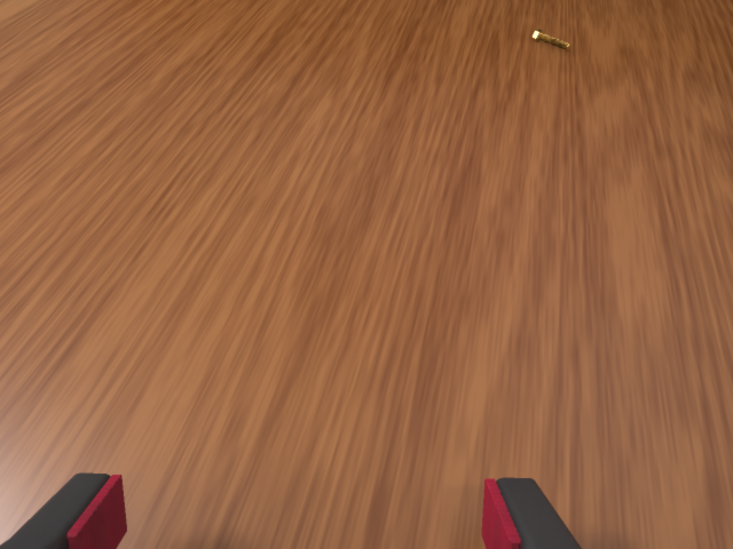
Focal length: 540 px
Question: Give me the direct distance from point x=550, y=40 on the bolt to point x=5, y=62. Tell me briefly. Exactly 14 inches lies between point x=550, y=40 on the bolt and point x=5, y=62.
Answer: No need to estimate: it's 14 inches.

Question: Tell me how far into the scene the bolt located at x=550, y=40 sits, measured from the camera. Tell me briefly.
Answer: The depth is 13.2 inches.

